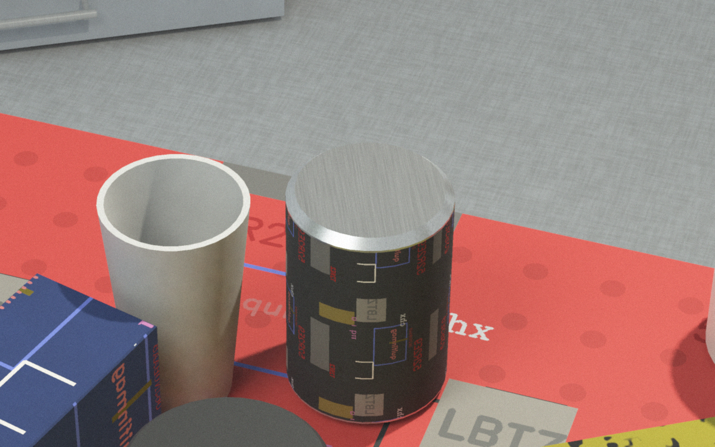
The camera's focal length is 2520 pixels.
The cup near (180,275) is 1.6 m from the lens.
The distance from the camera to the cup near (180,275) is 1.6 m.
